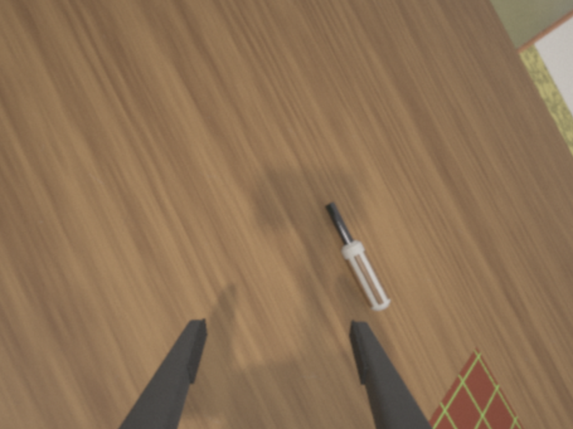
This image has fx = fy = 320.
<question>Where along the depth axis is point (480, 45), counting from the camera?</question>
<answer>543 mm</answer>
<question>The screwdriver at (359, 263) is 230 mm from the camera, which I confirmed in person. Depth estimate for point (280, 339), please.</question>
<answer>197 mm</answer>
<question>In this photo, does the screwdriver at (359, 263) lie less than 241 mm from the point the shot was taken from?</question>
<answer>yes</answer>
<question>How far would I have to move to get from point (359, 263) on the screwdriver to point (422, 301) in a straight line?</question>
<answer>85 mm</answer>
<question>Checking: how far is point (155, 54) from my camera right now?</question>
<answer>224 mm</answer>
